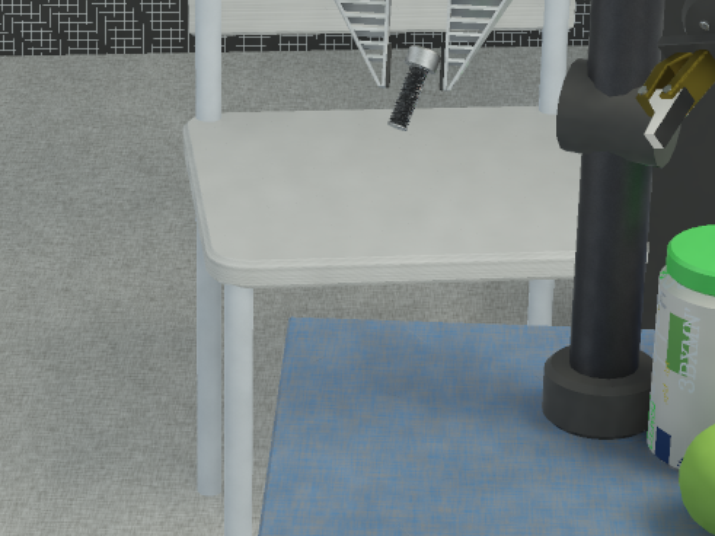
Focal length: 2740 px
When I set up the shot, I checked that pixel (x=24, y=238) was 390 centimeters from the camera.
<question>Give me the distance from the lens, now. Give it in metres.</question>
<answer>3.9 m.</answer>
